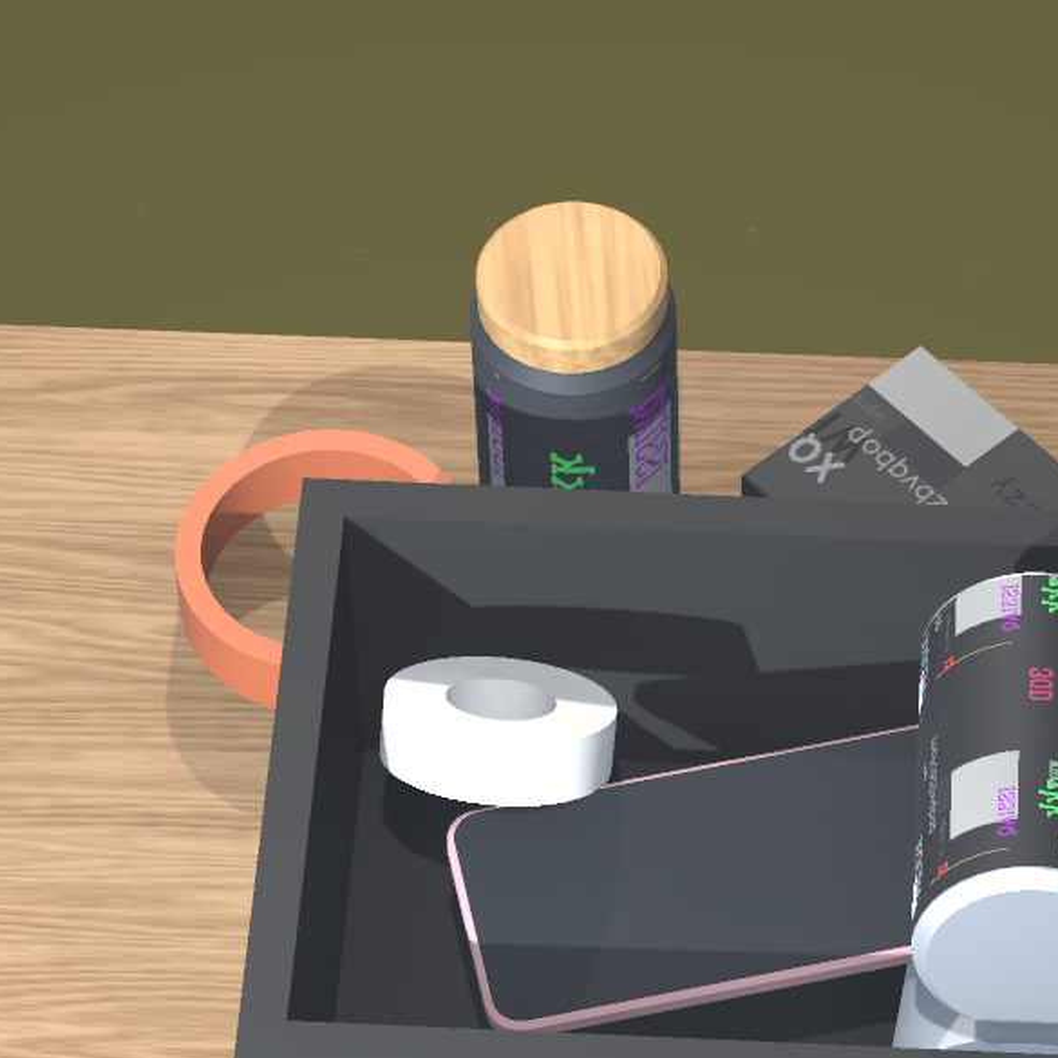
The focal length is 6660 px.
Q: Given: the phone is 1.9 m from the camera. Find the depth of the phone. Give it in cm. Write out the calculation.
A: Distance = 190.0 cm (from the question)
Answer: 190.0 cm
